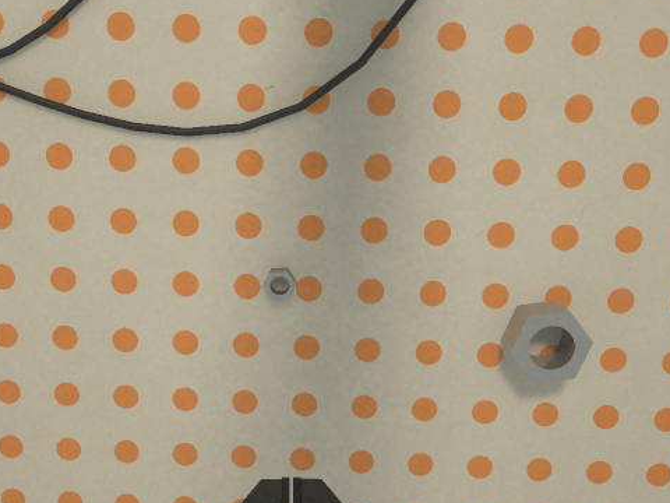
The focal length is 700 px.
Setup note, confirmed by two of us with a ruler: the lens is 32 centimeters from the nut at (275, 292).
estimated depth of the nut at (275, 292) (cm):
32
